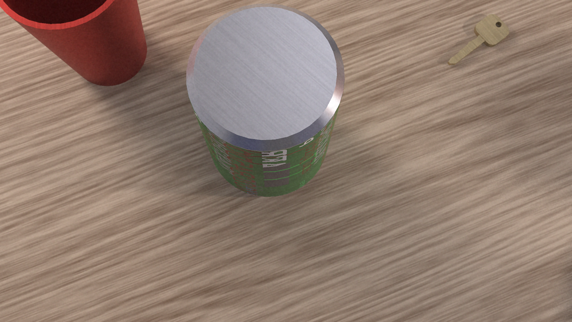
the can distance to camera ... 28.5 cm
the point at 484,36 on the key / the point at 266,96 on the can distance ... 19.5 cm
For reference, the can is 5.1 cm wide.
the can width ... 5.1 cm
